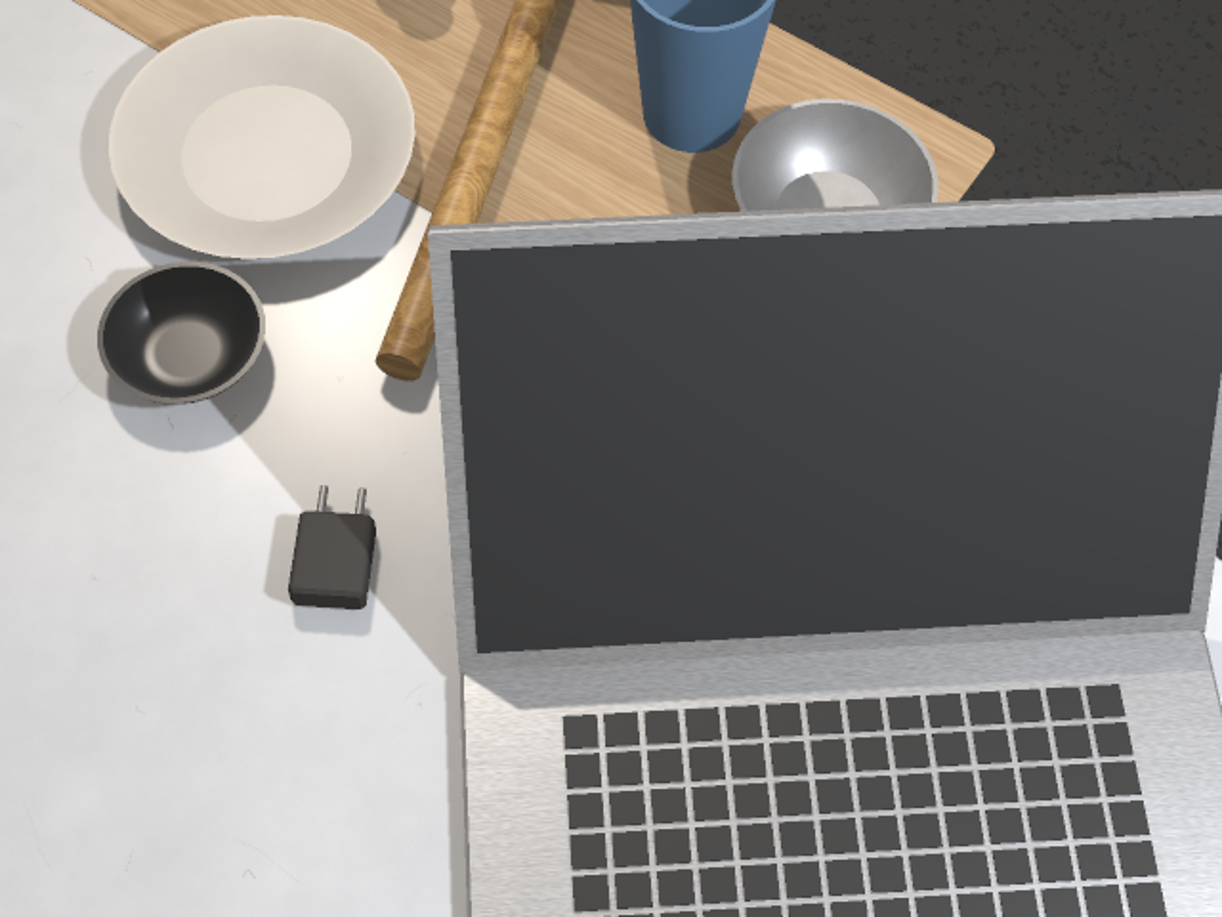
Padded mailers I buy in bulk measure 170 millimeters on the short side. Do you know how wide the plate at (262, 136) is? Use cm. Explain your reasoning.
Distance ≈ 104.3 cm
Endpoints: (109, 137), (413, 137)
Size in the image = 413 - 109 = 304 px
Focal length ≈ 1920 px
Physical size = distance · size in the image / focal length = 104.3 · 304 / 1920 = 16.5 cm
